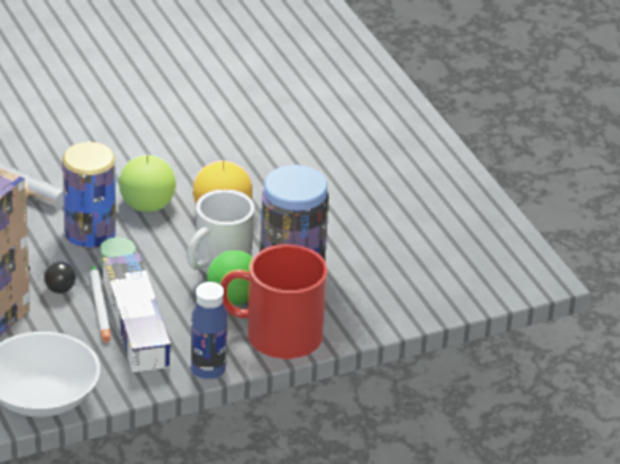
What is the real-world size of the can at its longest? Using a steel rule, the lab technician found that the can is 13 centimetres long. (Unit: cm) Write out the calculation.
Actual size ≈ 13.0 cm (from the question)
Answer: 13.0 cm
